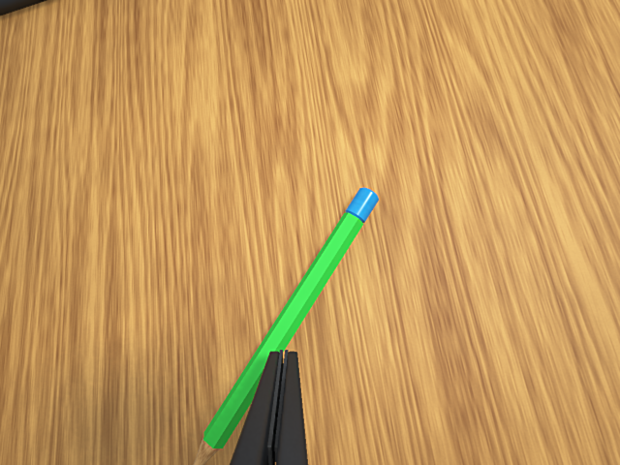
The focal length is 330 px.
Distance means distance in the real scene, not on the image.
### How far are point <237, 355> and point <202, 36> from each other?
About 0.189 meters.

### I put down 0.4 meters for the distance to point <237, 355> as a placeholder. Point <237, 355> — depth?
About 0.156 meters.

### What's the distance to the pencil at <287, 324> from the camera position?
About 0.146 meters.

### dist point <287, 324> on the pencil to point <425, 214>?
About 0.081 meters.

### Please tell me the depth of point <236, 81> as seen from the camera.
About 0.195 meters.

